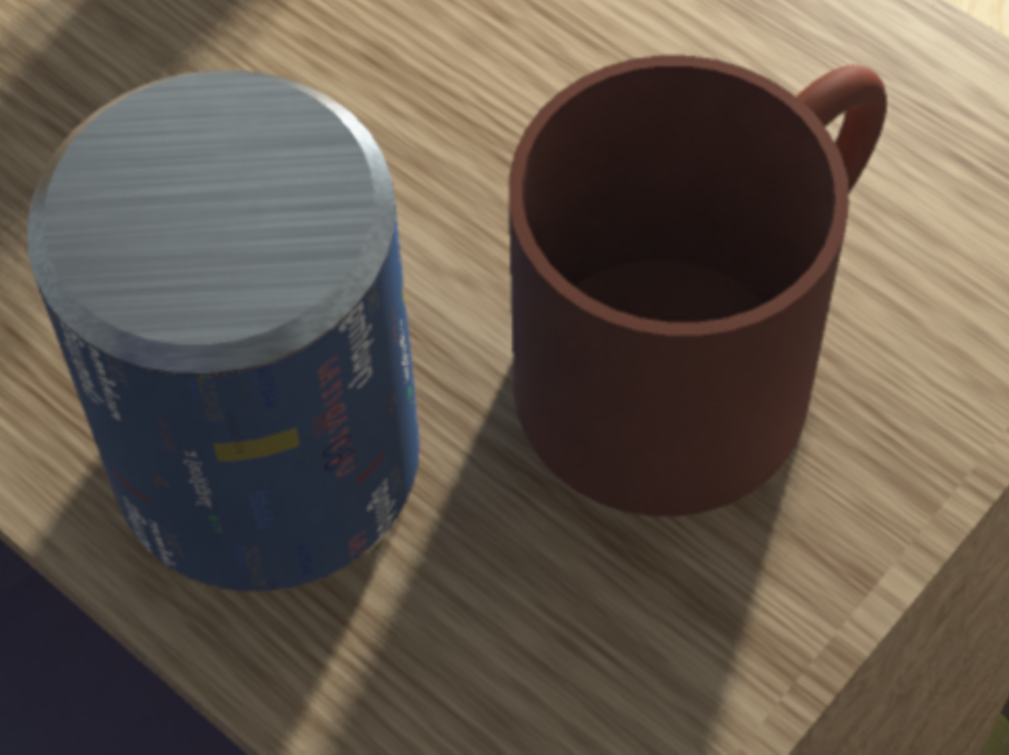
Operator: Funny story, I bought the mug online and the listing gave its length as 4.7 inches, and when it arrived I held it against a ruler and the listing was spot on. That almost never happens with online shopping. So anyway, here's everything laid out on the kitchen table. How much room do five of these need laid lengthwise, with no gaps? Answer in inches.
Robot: 23.5
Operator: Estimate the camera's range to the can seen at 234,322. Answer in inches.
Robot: 18
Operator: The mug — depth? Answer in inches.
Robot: 23.4
